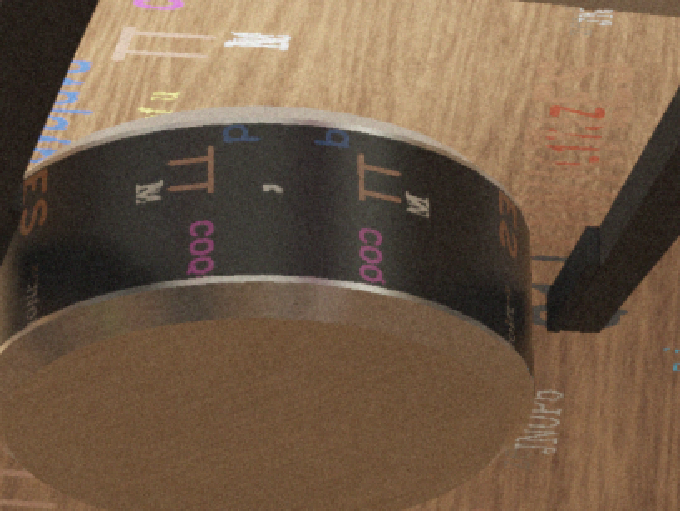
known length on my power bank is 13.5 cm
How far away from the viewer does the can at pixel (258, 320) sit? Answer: About 88.9 cm.
